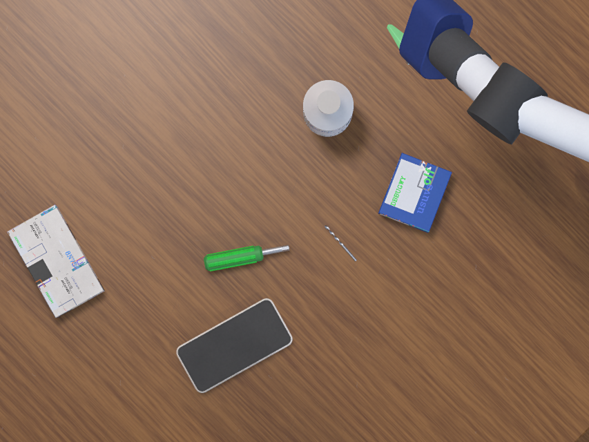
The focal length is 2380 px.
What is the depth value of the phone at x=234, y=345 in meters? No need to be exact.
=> 3.2 metres.
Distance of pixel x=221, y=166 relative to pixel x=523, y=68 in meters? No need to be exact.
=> 0.4 metres.
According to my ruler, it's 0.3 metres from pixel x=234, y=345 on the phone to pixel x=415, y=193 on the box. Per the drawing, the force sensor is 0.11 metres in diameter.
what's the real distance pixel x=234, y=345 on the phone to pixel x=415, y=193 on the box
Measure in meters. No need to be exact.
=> 0.3 metres.
